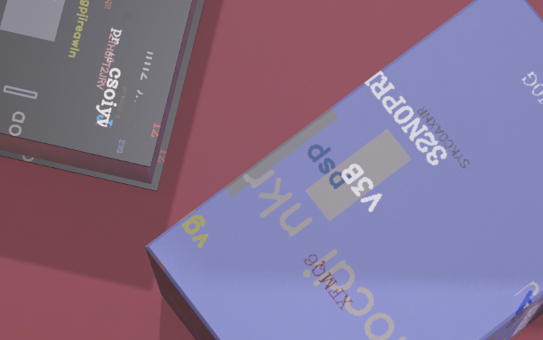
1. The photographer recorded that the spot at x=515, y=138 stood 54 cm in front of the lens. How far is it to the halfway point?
27 cm.
